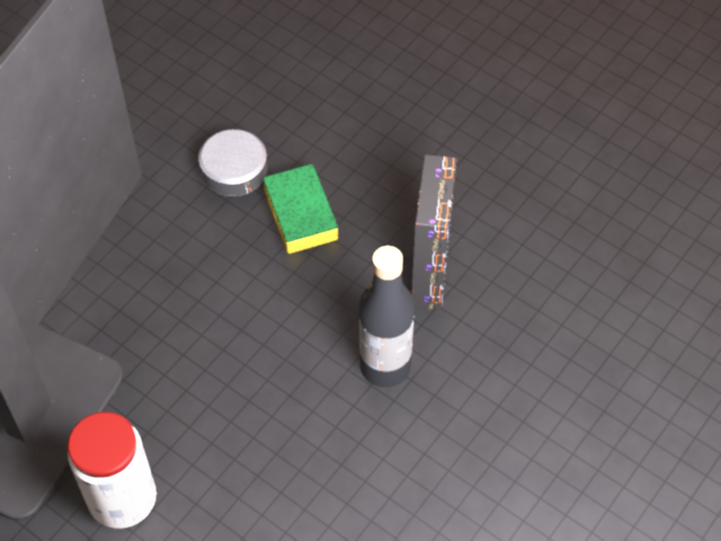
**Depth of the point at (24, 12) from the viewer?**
6.4ft.

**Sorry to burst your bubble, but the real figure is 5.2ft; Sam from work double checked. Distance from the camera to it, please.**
5.2ft.

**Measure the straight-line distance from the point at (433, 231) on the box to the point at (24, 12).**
2ft.

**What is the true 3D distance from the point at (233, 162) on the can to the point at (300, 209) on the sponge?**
0.3ft.

